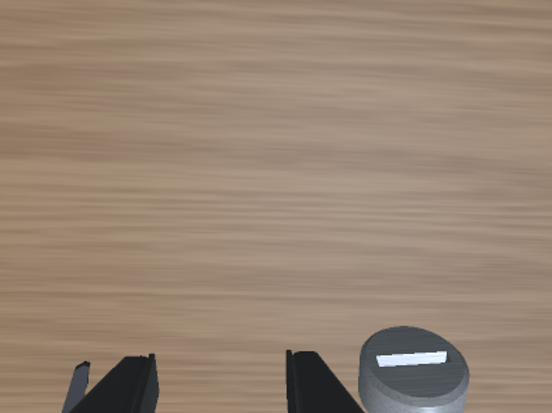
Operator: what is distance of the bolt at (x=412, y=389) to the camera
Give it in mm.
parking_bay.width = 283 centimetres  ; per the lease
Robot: 141
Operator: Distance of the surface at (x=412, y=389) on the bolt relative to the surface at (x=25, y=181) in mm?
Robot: 116
